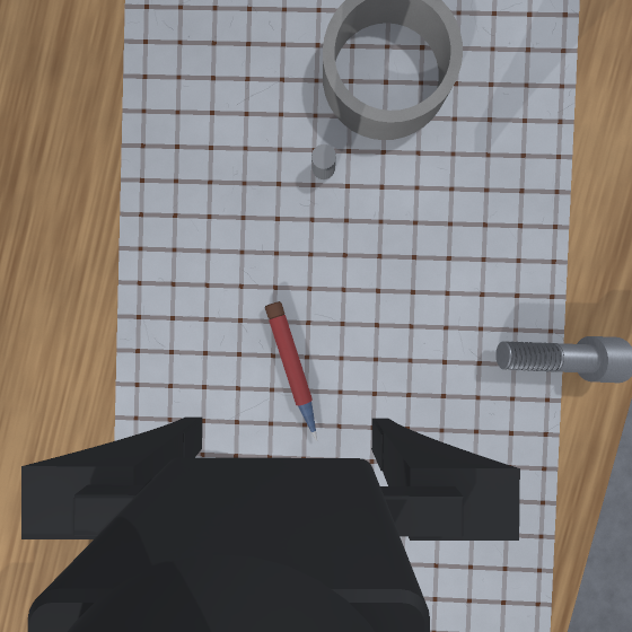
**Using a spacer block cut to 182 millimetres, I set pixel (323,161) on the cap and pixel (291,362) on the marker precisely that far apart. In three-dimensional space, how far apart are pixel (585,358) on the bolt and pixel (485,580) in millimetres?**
approx. 233 millimetres

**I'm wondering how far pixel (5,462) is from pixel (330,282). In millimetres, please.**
approx. 367 millimetres

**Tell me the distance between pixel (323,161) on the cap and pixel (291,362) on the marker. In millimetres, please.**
182 millimetres

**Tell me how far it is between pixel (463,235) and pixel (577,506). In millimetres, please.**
approx. 283 millimetres

